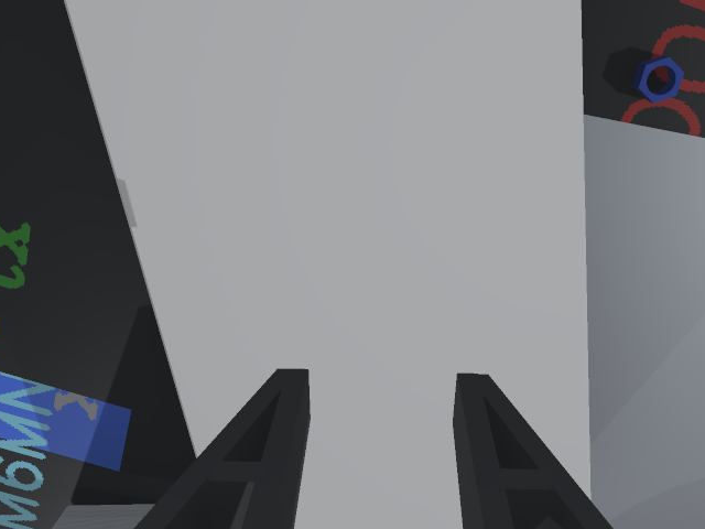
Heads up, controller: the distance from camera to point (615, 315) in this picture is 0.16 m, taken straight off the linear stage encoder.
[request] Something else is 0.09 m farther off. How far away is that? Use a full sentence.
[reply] That would be 0.25 m.
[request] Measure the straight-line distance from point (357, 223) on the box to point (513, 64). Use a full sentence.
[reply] Taking depth into account, point (357, 223) on the box and point (513, 64) are 0.04 m apart.
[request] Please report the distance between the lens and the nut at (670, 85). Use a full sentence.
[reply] Relative to the camera, the nut at (670, 85) sits at a depth of 0.14 m.
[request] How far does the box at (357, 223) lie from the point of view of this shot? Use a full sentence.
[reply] Measured from the camera, the box at (357, 223) is 0.12 m away.
